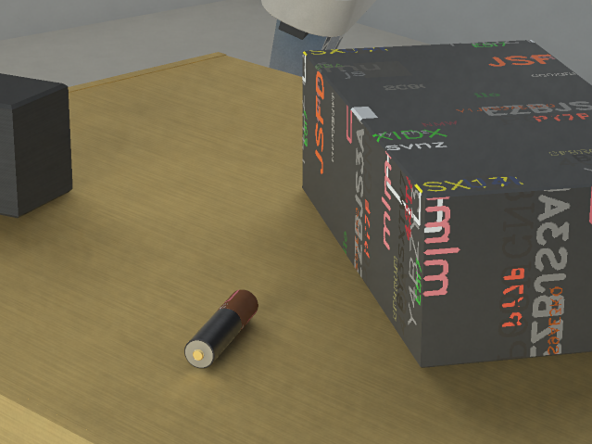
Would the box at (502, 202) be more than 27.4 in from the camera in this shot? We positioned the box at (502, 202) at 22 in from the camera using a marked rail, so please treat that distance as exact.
no

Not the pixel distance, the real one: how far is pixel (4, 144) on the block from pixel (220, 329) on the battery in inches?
6.3 in

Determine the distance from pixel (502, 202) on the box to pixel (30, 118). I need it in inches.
8.8 in

